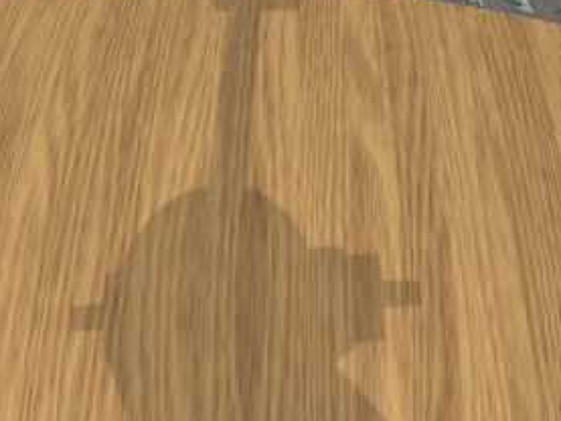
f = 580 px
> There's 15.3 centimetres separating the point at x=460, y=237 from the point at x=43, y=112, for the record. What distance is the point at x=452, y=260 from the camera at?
18.2 centimetres
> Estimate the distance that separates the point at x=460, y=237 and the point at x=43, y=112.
15.3 centimetres
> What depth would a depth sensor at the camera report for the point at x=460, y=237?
18.6 centimetres
